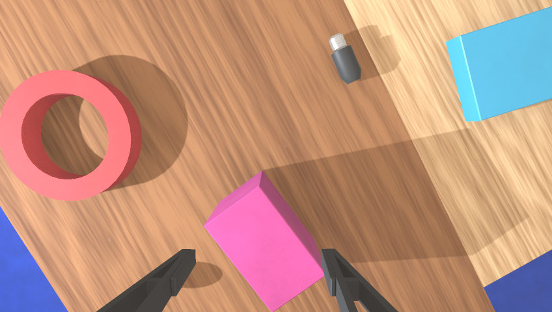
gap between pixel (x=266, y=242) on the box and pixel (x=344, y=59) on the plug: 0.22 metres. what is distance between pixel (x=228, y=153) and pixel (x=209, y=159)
Straight line: 0.025 metres.
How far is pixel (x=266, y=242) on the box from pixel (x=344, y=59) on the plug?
0.22 metres
